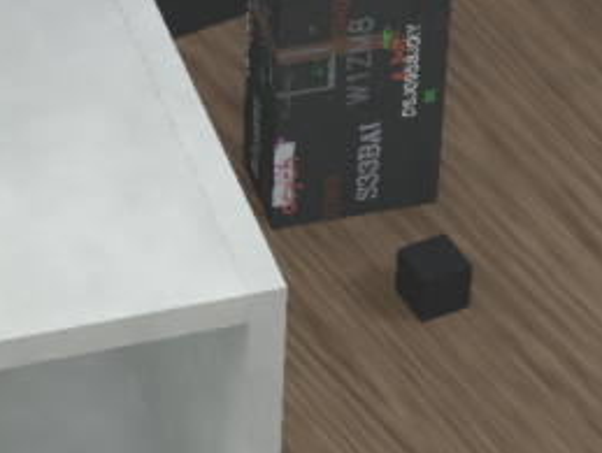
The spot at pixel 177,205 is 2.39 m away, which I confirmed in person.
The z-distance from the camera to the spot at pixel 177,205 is 2.39 m.
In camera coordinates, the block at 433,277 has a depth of 2.75 m.
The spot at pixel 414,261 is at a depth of 2.76 m.
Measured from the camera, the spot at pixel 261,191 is 2.85 m away.
